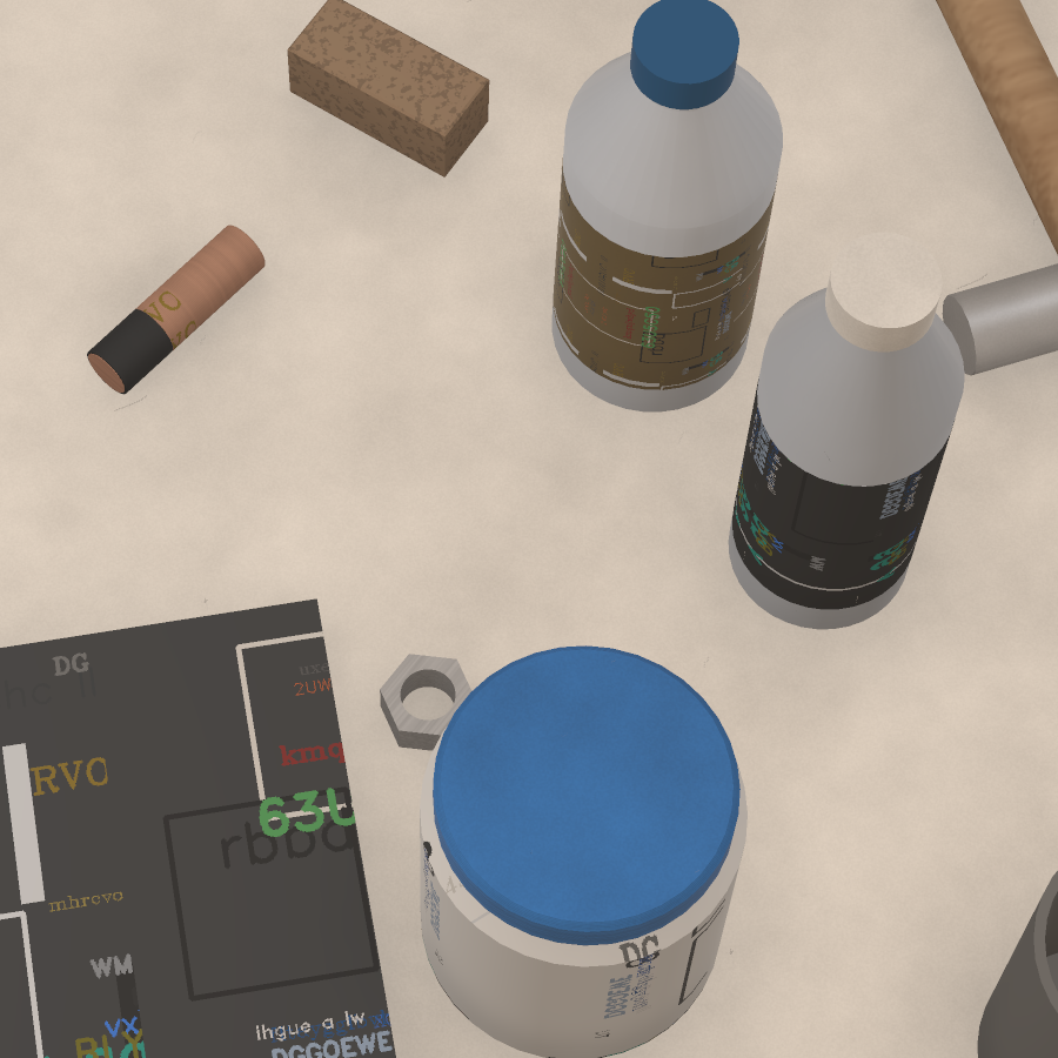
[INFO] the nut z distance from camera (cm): 98.4
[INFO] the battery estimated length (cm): 6.7
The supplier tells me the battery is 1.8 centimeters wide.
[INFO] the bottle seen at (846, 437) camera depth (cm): 88
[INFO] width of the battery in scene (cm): 1.8
